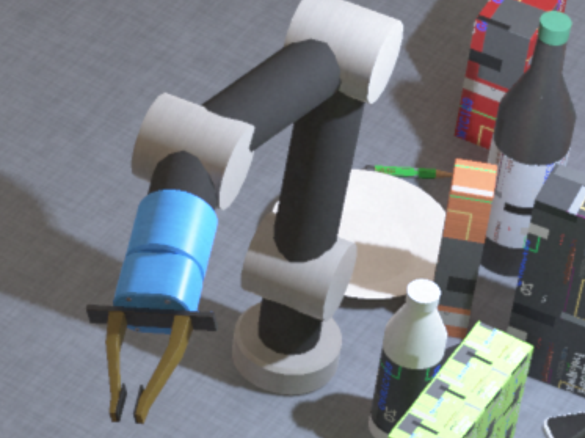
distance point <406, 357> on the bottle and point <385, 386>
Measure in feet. 0.2 feet
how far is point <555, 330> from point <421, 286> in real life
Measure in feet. 0.6 feet
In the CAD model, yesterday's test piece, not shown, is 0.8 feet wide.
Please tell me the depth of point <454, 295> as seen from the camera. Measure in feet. 11.9 feet
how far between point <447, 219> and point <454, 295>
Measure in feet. 0.3 feet
